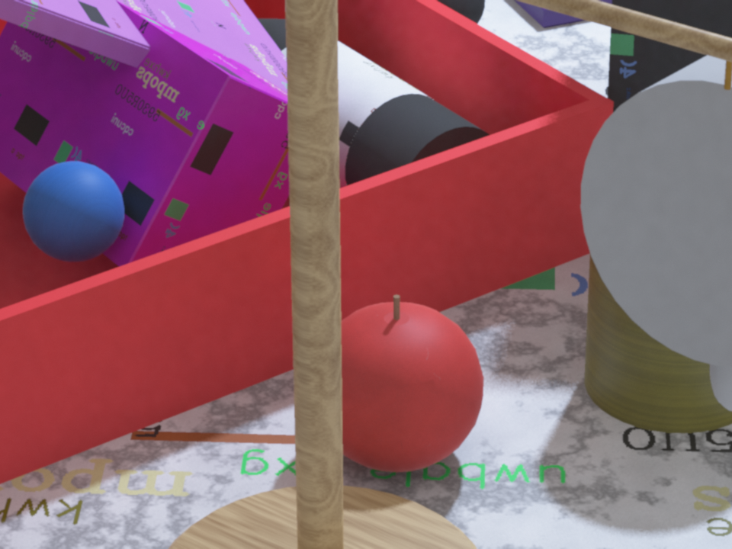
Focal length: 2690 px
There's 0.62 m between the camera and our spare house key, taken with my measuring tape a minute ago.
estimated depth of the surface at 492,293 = 1.2 m
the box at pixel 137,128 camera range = 1.16 m
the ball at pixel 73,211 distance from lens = 1.12 m
